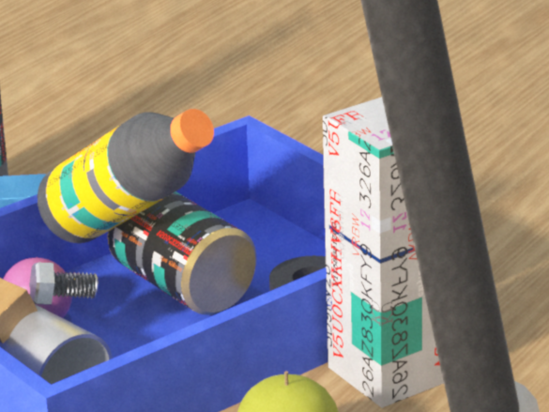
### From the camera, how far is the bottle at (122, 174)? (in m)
About 1.71 m from the camera.

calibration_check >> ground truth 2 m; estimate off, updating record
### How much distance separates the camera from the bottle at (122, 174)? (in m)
That's 2 m.

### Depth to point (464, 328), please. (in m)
The depth is 1.66 m.

